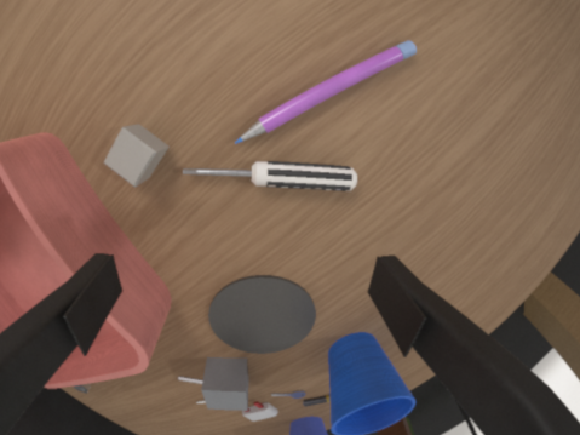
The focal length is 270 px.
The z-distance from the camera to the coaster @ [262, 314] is 229 mm.
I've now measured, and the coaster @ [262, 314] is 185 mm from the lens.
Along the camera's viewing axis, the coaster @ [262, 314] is 185 mm out.
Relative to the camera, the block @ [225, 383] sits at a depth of 181 mm.
